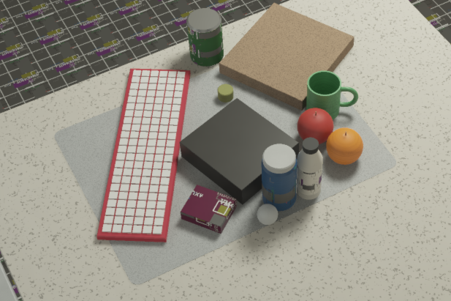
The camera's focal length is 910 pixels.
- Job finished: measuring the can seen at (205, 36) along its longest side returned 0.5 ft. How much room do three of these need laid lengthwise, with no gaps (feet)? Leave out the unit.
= 1.5
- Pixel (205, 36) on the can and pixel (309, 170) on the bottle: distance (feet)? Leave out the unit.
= 1.6
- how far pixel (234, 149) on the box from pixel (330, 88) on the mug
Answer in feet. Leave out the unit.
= 1
